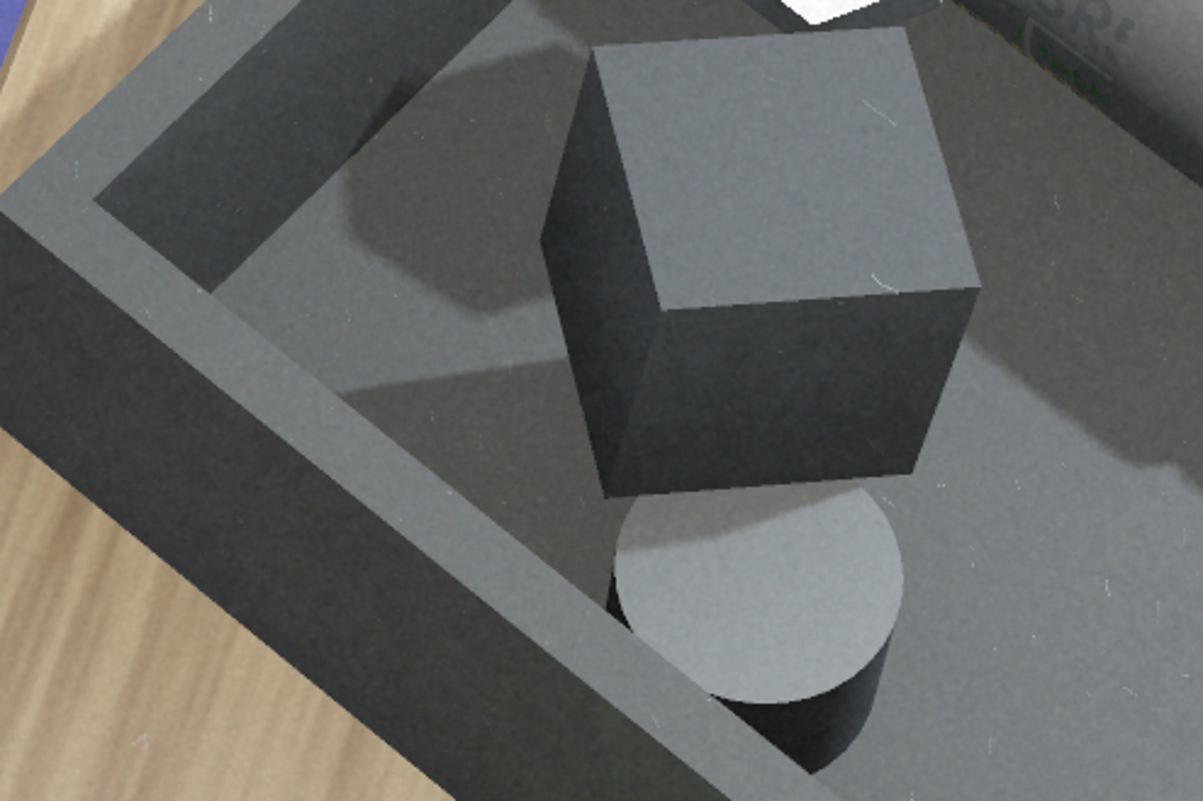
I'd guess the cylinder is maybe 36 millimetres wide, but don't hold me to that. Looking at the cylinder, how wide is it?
44 millimetres
